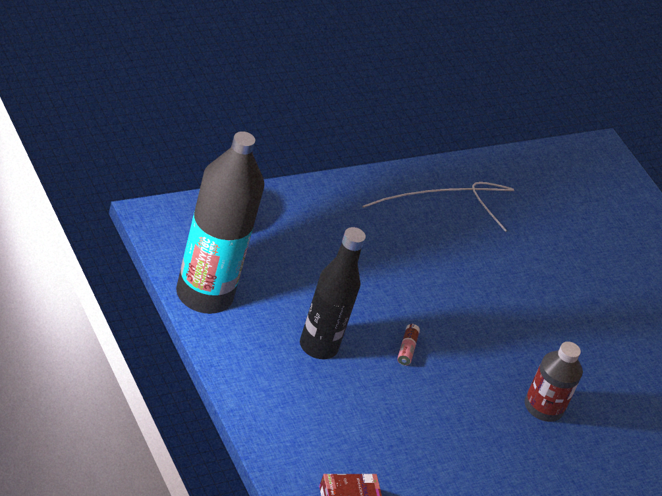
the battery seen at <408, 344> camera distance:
2.79 metres
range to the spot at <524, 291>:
2.96 metres
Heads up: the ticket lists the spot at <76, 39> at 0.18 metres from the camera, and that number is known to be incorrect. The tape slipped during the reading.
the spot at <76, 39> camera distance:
4.18 metres
